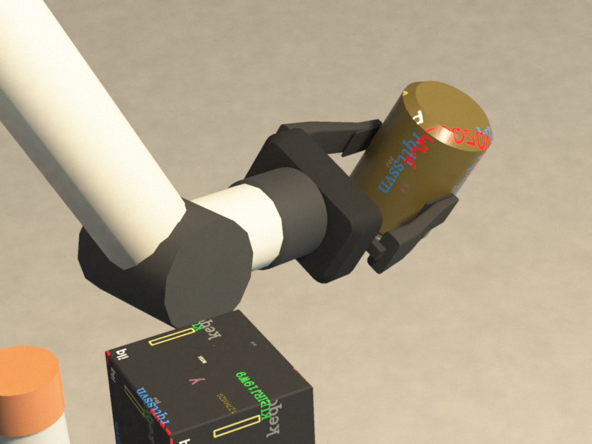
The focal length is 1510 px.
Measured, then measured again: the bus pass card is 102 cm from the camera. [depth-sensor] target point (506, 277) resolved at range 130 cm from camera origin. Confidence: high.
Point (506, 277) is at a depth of 130 cm.
